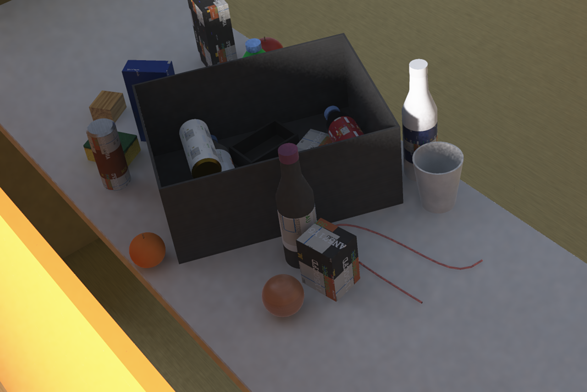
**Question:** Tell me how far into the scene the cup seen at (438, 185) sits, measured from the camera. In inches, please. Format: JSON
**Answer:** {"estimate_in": 61.9}

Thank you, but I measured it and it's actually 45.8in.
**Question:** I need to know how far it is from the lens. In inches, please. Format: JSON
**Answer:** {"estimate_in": 45.8}

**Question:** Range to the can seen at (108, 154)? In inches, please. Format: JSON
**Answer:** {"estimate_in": 49.5}

